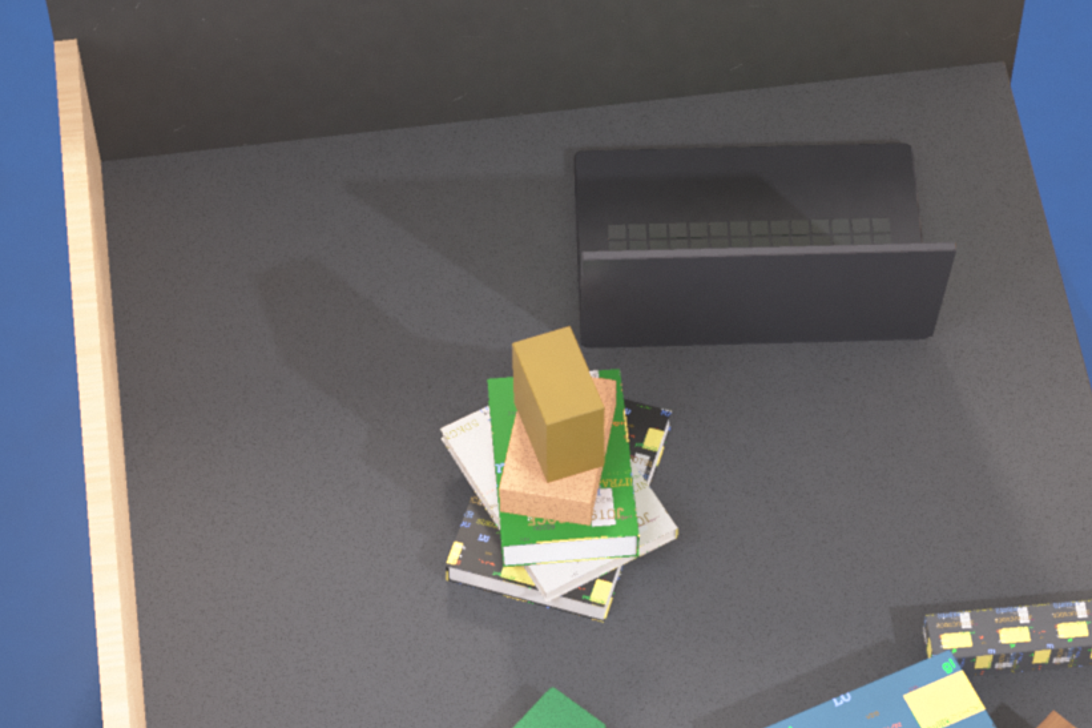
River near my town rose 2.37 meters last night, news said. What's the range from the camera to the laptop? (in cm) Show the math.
Actual size ≈ 32.2 cm
Edge pixels: (577, 249), (923, 240)
Size in the image = √((923 − 577)² + (249 − 240)²) = 346 px
Focal length ≈ 3390 px
Depth = focal length × actual size ÷ size in the image = 3390 × 32.2 ÷ 346 = 315.5 cm
